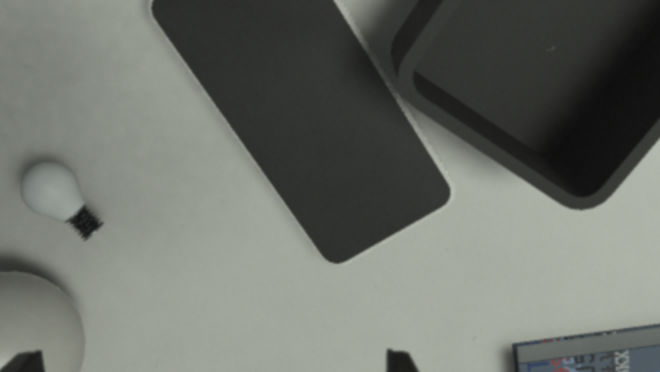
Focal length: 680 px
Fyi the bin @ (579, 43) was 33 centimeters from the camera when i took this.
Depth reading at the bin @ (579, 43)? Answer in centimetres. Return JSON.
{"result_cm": 33}
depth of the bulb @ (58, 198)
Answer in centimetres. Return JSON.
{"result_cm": 34.6}
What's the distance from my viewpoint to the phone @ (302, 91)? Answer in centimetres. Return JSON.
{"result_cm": 33.7}
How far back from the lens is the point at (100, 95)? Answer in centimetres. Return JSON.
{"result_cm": 35.3}
